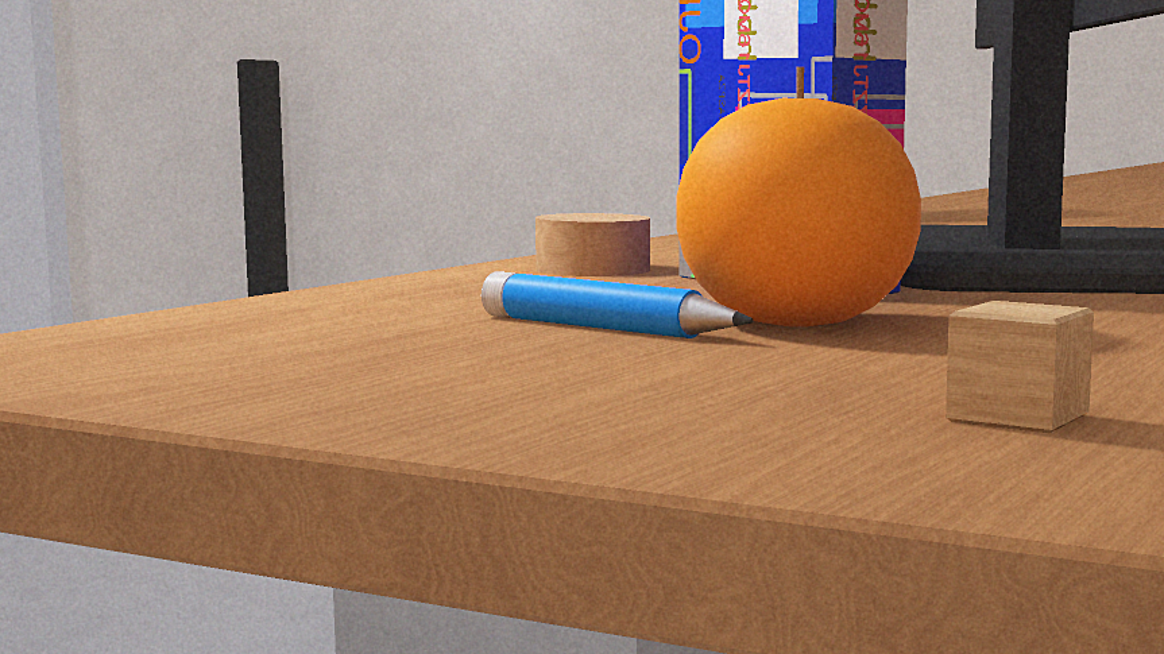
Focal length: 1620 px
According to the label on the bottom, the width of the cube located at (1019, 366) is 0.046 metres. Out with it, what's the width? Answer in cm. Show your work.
Actual size = 4.6 cm, as given
There's nothing to calculate: the width is 4.6 cm.
